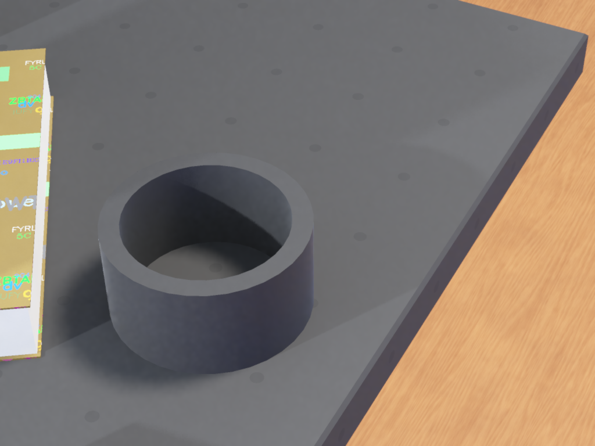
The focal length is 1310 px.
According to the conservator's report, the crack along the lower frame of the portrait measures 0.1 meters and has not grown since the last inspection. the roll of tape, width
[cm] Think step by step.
Distance ≈ 56.9 cm
Edges: (102, 263), (313, 263)
Size in pixels = 313 - 102 = 211 px
True size = distance · size in pixels / focal length = 56.9 · 211 / 1310 = 9.2 cm
